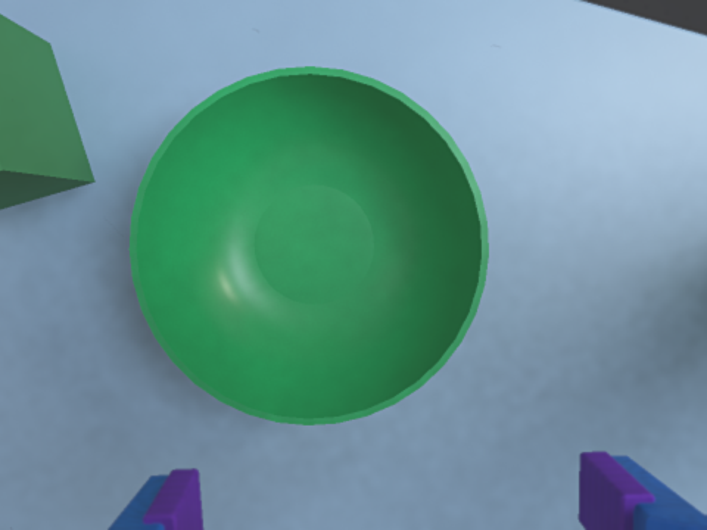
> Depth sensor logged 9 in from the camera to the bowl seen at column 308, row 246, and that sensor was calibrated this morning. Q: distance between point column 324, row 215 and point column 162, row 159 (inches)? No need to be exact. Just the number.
3
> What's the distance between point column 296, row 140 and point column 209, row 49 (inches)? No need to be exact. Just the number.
2
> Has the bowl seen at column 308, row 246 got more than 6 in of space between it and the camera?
yes
